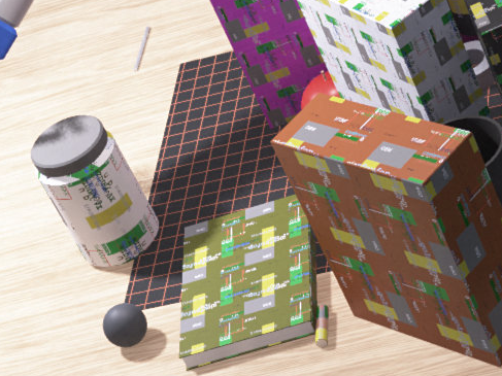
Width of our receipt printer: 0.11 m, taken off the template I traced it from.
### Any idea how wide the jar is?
I'd say 0.08 m.

